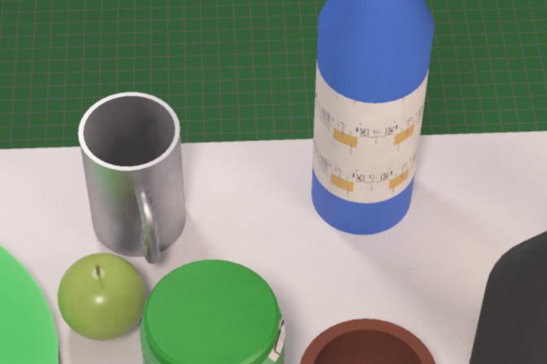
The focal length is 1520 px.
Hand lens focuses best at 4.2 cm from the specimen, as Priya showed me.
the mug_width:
7 cm
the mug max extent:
12 cm
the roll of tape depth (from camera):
105 cm
